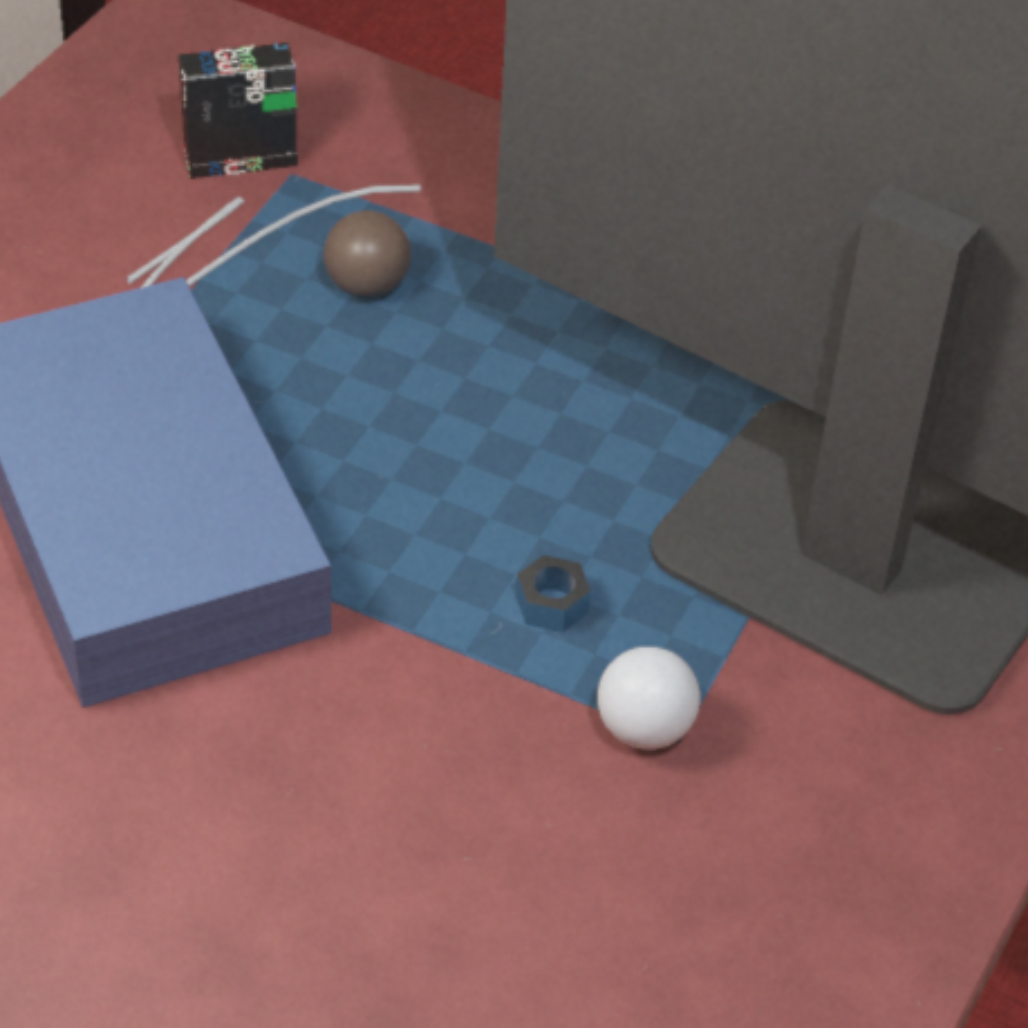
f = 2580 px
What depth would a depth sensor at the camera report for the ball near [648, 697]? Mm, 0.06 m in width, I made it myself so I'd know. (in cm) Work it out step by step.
Physical span ≈ 6.0 cm (your figure)
Endpoints: (599, 698), (697, 698)
Apparent span = 697 − 599 = 98 px
Distance from the camera = focal length × physical span ÷ apparent span = 2580 × 6.0 ÷ 98 = 158.0 cm
